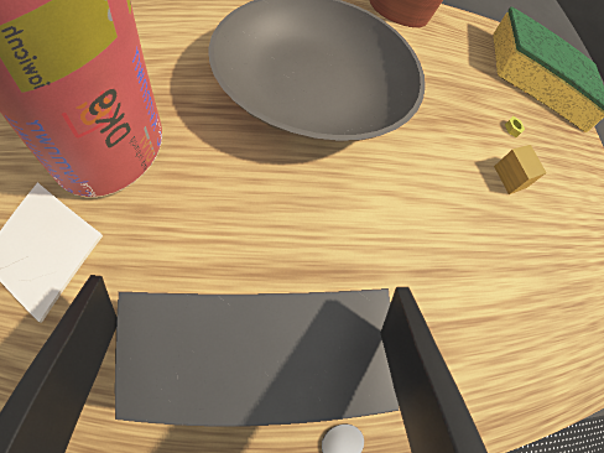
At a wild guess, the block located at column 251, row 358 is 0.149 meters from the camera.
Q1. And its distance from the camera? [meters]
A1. Approximately 0.117 meters.

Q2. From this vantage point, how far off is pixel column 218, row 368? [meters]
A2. Approximately 0.114 meters.

